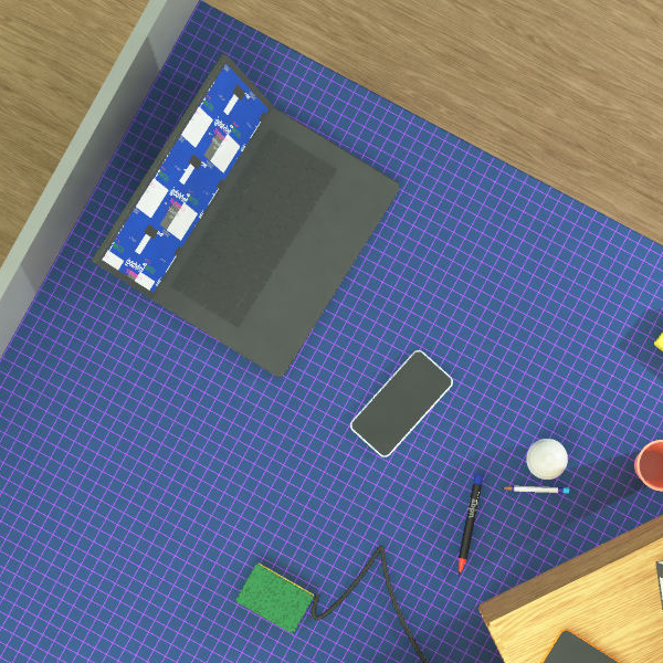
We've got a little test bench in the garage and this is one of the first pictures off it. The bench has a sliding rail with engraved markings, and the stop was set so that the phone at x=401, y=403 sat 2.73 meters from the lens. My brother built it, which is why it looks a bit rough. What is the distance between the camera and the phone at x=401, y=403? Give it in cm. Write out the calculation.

Distance from the camera = 273.0 cm, as given
No estimate is needed, so the answer is 273.0 cm.
